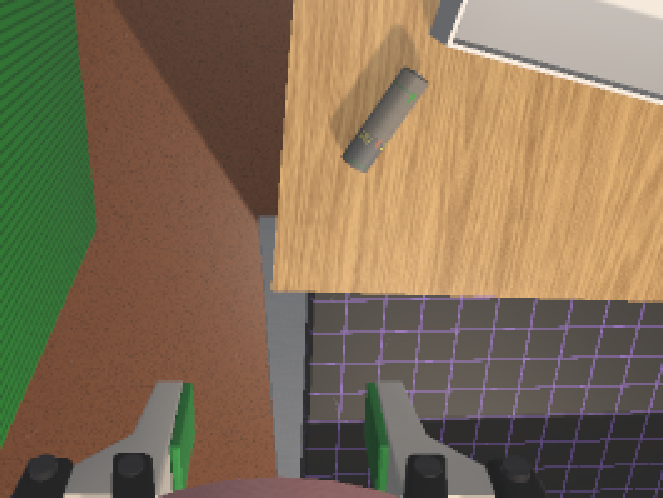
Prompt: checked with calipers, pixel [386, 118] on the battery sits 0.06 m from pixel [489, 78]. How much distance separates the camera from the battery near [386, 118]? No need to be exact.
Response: 0.32 m

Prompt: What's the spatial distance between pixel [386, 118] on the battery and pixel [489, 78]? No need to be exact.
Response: 0.06 m

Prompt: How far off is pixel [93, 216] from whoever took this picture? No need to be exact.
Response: 1.04 m

